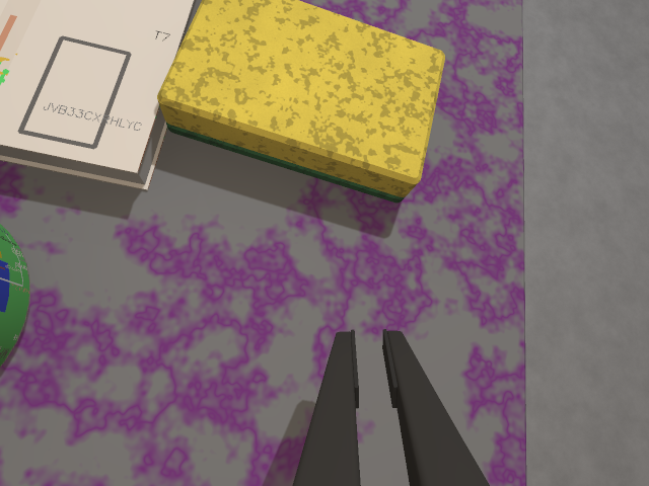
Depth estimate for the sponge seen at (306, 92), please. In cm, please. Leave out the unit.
17.5
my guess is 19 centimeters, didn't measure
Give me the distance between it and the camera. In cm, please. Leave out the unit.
17.5
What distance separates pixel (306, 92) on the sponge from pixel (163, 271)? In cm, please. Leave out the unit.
9.7
